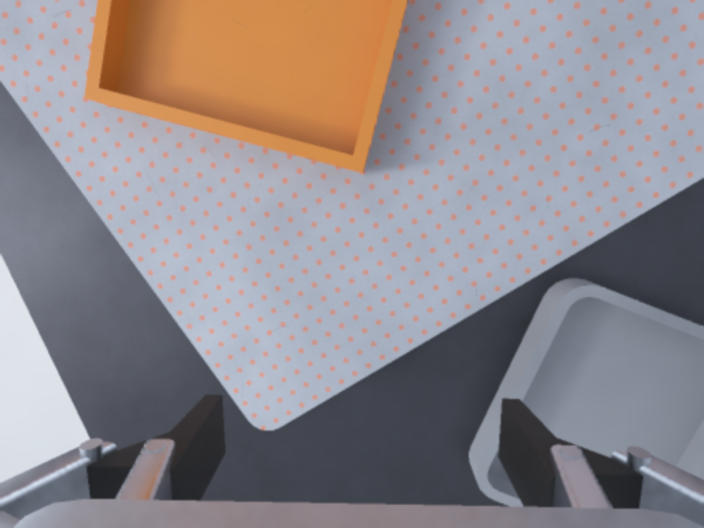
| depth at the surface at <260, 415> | 22 cm |
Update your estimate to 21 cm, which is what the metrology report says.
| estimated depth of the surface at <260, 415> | 21 cm |
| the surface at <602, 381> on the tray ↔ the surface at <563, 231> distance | 7 cm |
